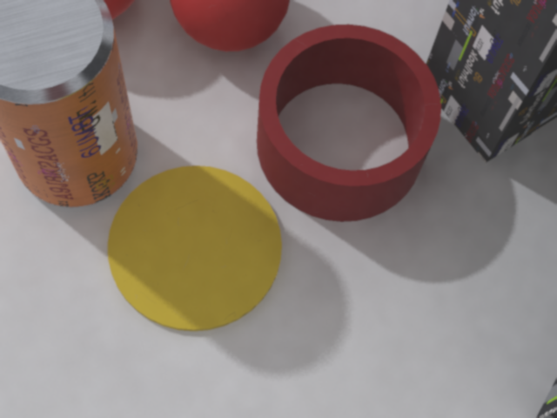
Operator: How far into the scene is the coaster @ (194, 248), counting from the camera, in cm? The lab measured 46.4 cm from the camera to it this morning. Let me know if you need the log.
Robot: 46.4 cm
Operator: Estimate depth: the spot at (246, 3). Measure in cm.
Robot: About 46.5 cm
